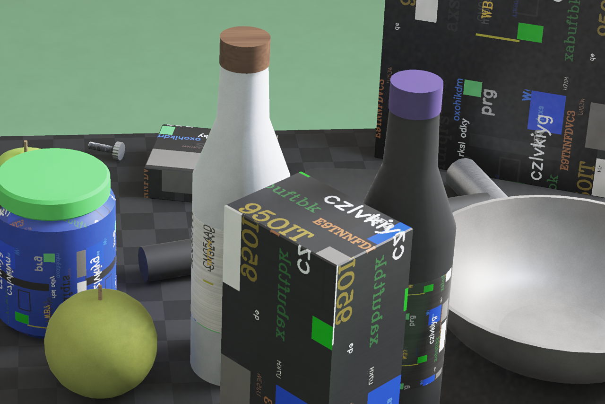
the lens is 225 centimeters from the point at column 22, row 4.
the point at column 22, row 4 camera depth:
225 centimeters
